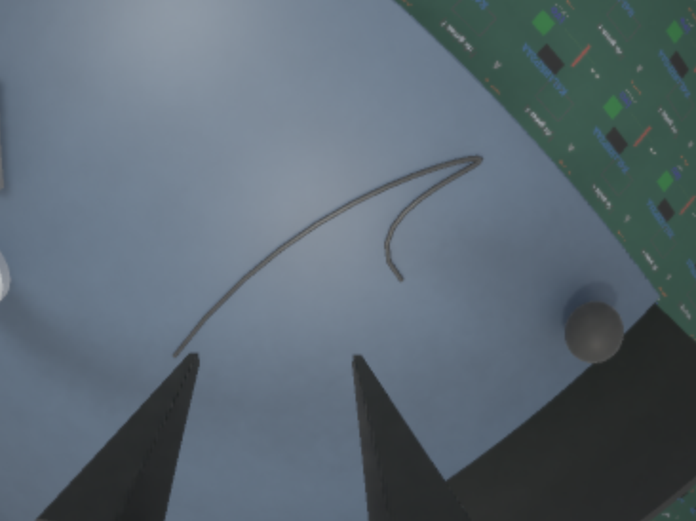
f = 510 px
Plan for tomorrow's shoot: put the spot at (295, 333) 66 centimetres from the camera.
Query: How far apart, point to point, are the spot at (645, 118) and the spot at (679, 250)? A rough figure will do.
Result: The distance is about 51 centimetres.
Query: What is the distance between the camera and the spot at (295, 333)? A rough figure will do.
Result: The camera is 52 centimetres from the spot at (295, 333).
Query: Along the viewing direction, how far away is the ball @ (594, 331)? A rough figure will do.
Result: Close to 48 centimetres.
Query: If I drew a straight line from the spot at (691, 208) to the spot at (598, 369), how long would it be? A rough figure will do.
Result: 112 centimetres or so.
